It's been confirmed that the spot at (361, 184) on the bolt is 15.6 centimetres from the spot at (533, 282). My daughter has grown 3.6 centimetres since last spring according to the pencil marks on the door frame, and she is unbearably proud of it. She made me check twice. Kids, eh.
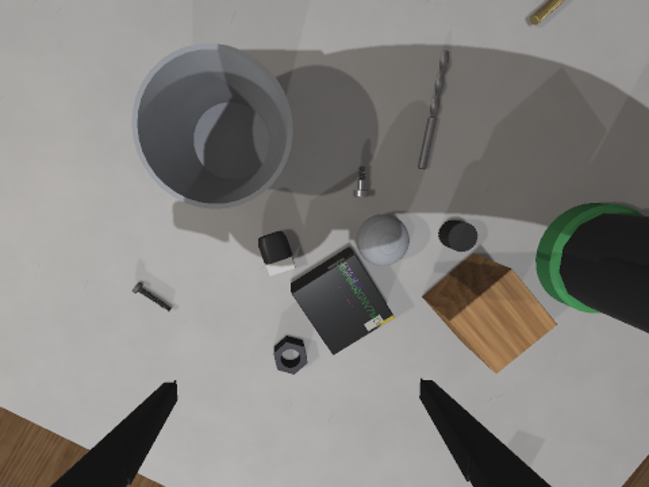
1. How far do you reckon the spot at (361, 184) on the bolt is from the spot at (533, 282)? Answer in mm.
156
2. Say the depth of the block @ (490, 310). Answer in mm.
244
